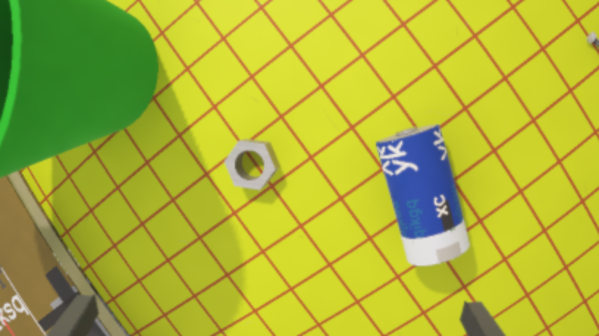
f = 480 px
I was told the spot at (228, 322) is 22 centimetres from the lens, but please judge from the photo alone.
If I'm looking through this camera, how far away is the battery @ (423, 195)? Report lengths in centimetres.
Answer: 17.2 centimetres
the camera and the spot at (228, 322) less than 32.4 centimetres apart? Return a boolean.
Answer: True
